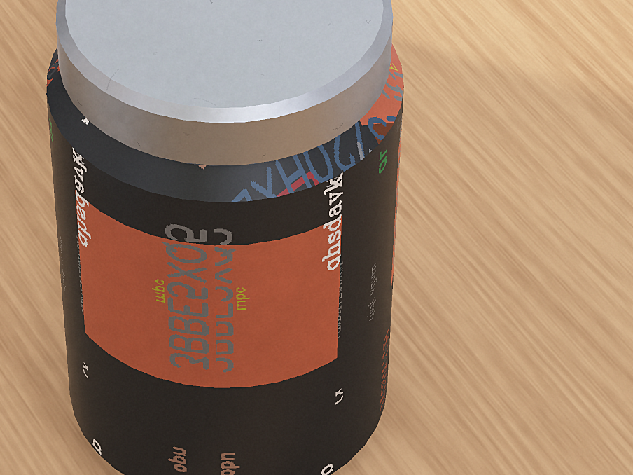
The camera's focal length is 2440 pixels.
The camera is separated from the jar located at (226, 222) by 48 centimeters.
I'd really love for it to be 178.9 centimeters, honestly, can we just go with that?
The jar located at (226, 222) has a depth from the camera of 48 centimeters.
